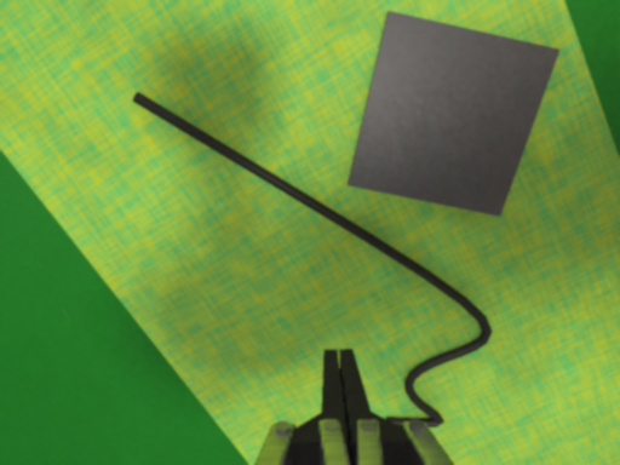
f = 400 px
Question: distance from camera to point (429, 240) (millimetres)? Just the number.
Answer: 252

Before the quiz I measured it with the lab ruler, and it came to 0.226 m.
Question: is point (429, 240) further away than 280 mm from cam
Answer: No.

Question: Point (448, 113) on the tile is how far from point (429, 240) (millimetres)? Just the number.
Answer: 69

